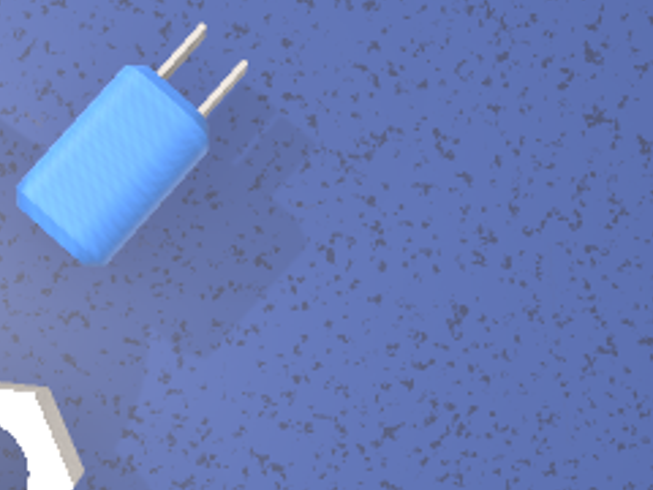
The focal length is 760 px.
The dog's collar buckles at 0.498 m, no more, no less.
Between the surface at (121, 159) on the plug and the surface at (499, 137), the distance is 0.096 m.
